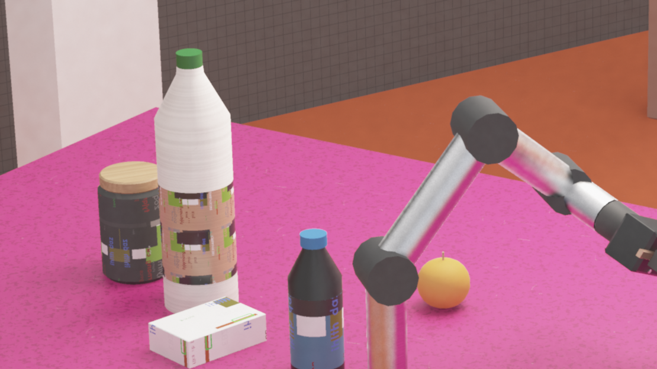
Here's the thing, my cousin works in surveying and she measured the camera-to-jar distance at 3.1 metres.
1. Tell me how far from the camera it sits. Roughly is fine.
3.1 metres
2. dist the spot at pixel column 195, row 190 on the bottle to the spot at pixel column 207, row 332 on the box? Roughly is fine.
approximately 0.2 metres
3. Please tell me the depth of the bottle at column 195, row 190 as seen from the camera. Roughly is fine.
approximately 3 metres
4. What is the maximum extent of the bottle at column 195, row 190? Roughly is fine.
approximately 0.3 metres
